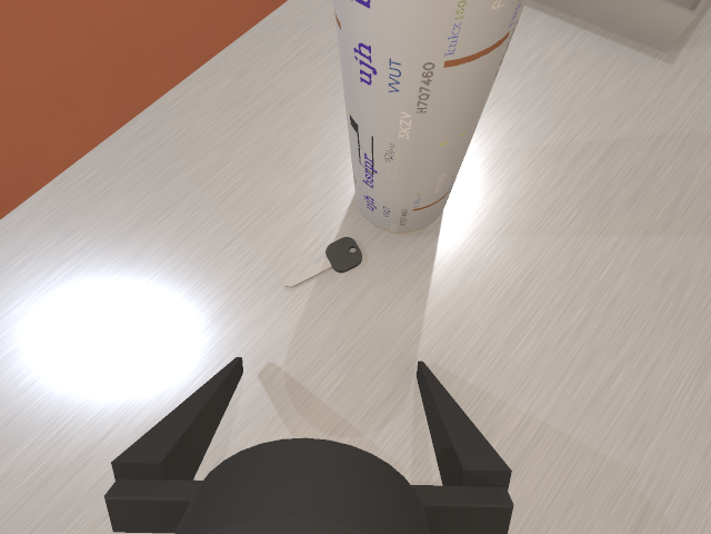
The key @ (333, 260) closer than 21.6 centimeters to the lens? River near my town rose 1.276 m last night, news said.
yep
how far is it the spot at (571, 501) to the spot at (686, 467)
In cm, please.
approximately 5.2 centimeters
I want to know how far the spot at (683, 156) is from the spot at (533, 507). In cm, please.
approximately 21 centimeters
